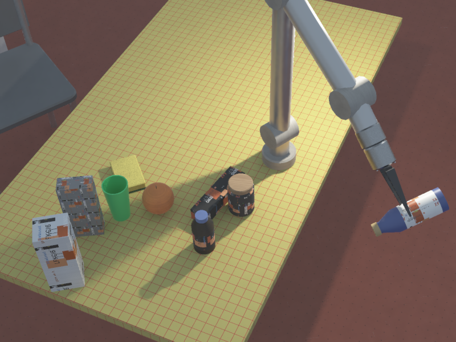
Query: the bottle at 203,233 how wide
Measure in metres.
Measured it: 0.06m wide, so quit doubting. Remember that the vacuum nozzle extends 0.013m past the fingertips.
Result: 0.06
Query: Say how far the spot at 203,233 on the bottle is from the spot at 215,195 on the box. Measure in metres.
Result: 0.19
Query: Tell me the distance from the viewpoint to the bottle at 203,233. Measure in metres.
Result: 2
